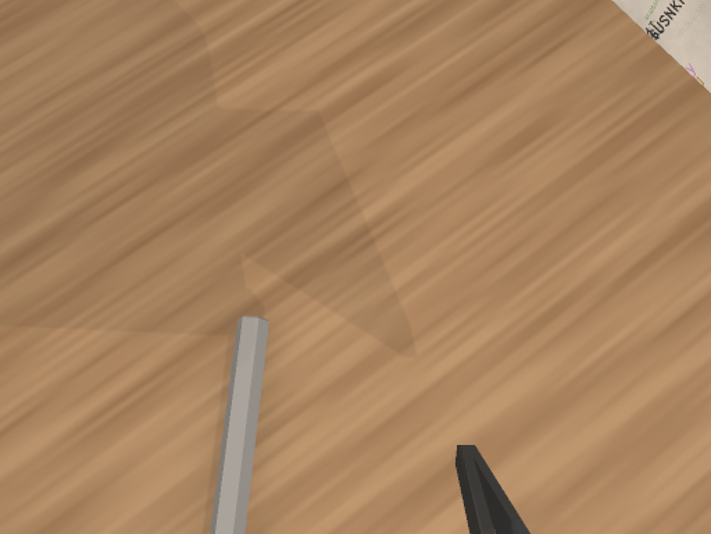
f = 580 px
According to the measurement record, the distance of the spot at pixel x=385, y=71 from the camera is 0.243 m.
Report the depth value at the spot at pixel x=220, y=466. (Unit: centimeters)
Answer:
roughly 19.4 centimetres
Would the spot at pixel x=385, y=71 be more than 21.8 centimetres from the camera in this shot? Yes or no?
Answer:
yes
